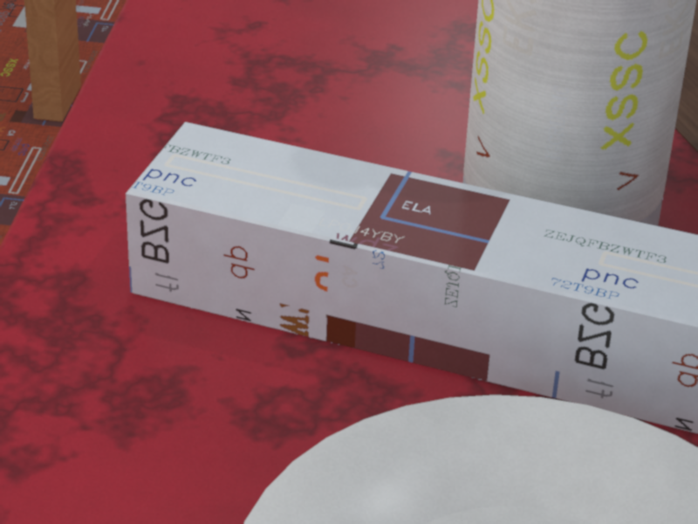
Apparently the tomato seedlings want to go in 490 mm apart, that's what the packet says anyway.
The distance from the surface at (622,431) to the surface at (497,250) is 65 mm.
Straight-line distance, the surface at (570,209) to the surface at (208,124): 161 mm.
